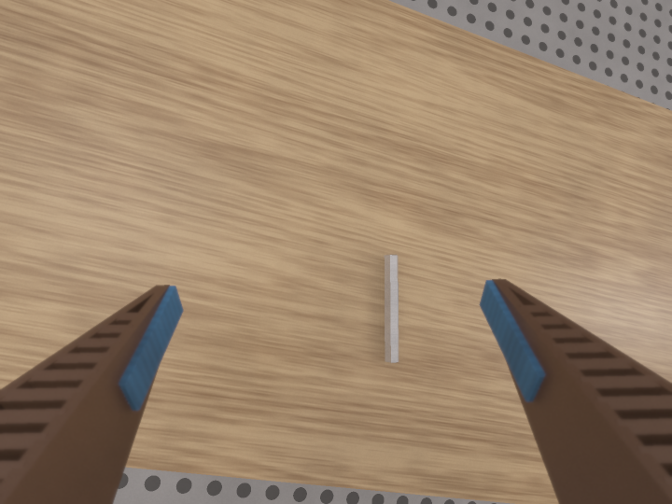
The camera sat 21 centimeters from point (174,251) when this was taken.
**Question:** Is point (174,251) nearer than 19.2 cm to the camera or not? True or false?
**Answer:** false

